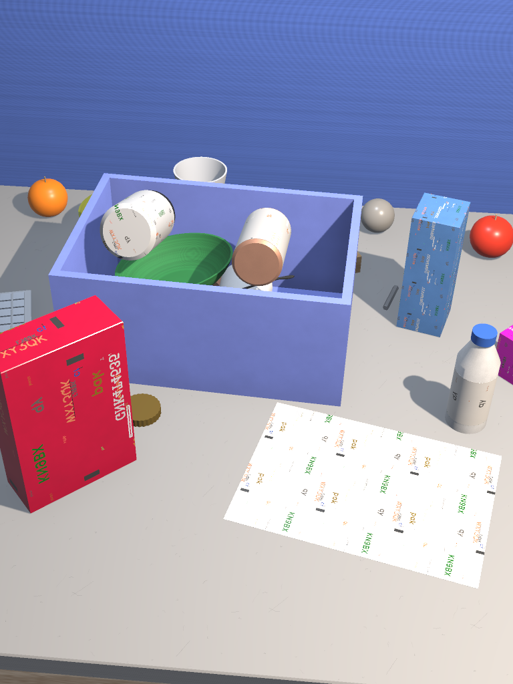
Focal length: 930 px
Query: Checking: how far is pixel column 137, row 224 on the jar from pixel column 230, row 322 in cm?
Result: 18.2
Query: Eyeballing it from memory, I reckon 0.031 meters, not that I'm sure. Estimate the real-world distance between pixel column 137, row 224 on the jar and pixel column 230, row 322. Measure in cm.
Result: 18.2
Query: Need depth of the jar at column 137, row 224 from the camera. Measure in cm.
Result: 121.9
